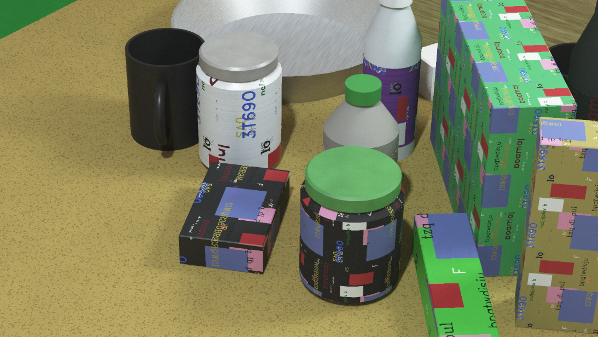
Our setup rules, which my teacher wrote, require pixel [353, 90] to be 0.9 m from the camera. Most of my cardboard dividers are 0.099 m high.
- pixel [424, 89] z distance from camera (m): 1.334
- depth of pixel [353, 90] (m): 1.072
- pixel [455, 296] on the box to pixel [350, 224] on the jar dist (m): 0.098
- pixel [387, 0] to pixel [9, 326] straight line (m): 0.428
